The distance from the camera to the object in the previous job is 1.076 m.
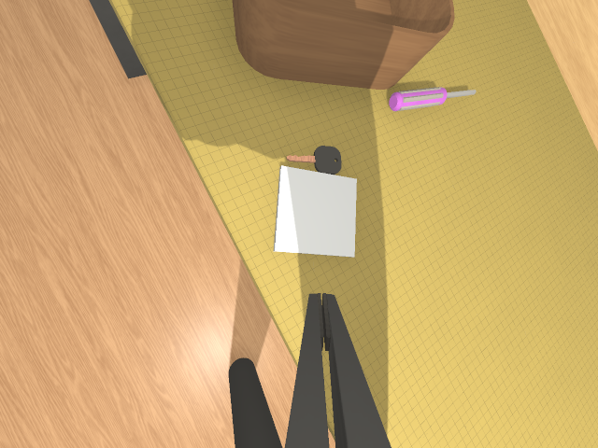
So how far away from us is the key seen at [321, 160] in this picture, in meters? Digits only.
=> 0.244
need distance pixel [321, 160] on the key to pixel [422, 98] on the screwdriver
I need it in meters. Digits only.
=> 0.138
